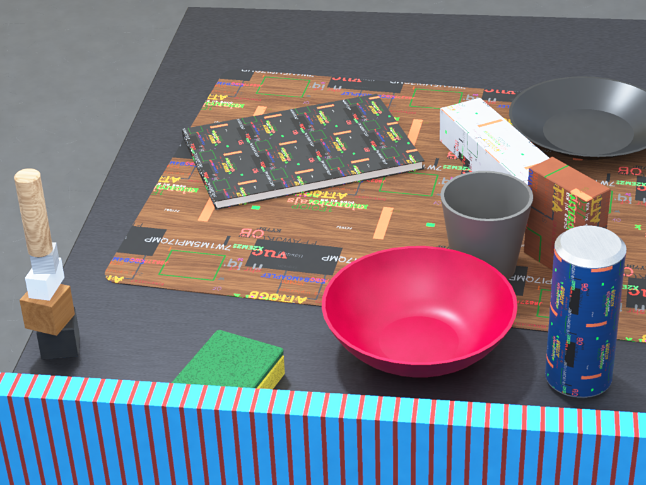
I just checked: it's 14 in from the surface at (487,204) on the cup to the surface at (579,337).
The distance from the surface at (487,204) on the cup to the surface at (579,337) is 14 in.
